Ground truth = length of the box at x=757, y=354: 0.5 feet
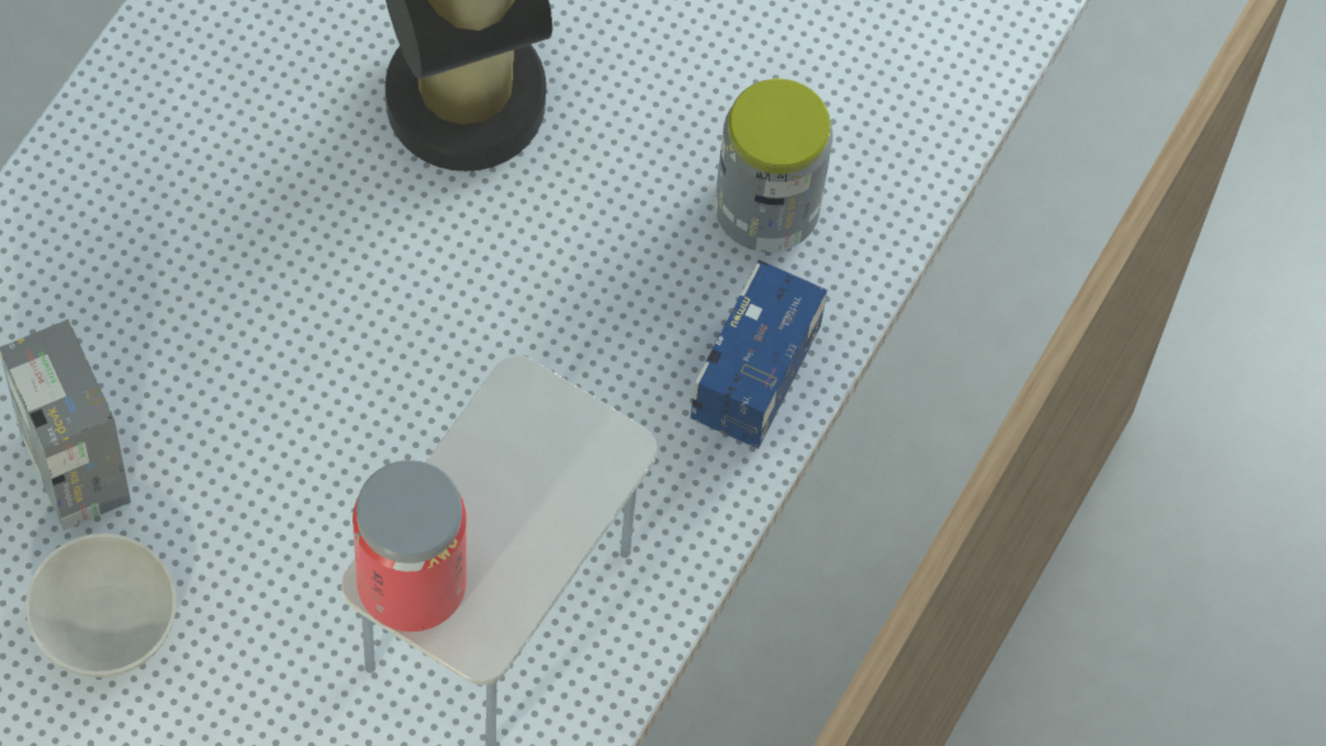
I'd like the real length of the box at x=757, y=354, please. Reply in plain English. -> 0.5 feet end to end.
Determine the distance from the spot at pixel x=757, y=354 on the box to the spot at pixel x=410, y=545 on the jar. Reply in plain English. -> Straight line: 1.7 feet.
